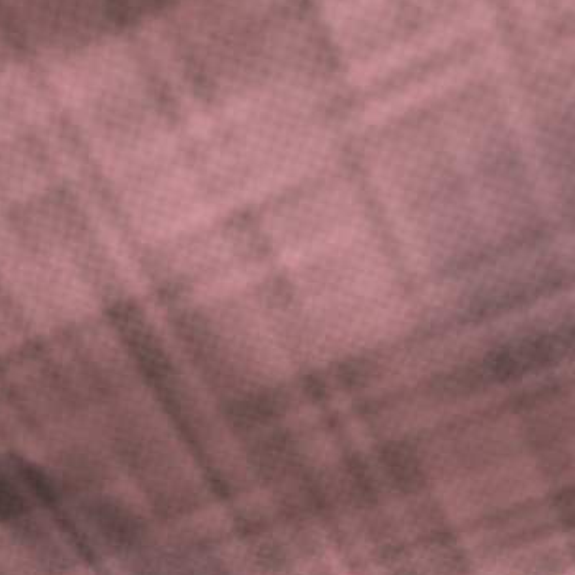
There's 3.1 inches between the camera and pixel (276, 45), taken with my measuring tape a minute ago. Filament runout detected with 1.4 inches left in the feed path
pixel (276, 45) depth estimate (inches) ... 3.1
